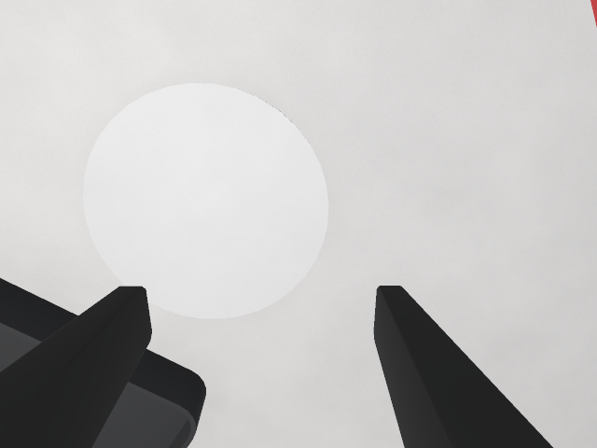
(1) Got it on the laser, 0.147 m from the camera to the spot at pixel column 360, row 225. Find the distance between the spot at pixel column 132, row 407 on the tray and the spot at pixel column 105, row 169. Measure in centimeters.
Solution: 10.3
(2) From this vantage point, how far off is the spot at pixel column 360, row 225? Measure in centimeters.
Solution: 14.7
